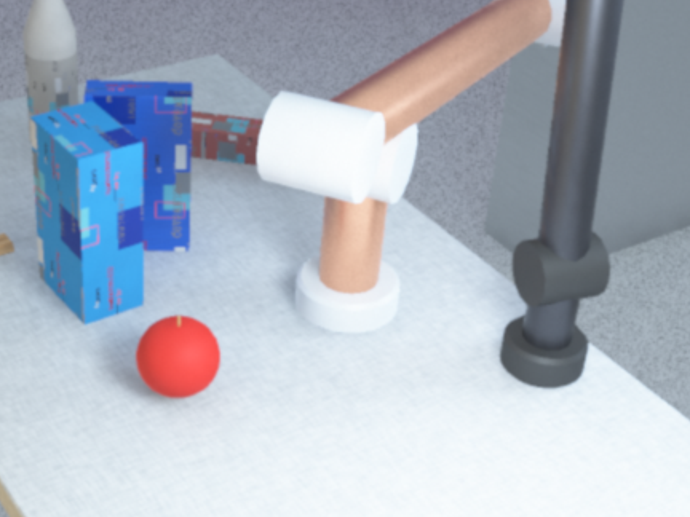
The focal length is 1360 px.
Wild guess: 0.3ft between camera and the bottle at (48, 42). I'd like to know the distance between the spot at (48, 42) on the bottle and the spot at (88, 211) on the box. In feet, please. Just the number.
1.2
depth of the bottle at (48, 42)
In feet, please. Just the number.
5
